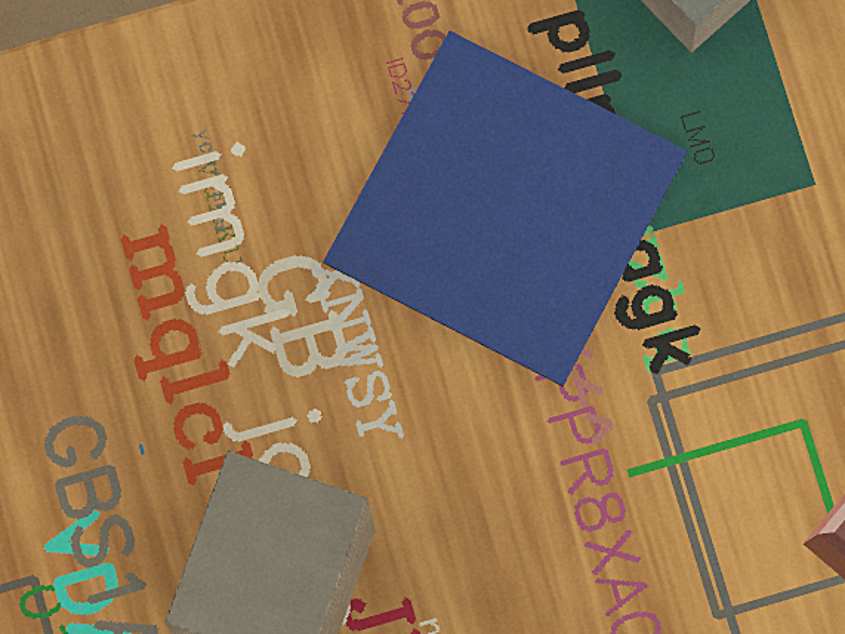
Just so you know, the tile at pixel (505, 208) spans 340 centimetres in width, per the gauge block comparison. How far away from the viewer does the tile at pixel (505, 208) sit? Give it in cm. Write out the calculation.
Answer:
340 centimetres can't be right, so I'll go by the picture.
Real size ≈ 7.8 cm
Edges: (386, 144), (623, 269)
Apparent size = √((623 - 386)² + (269 - 144)²) = 268 px
Focal length ≈ 3790 px
Distance = focal length × real size / apparent size = 3790 × 7.8 / 268 = 110.3 cm
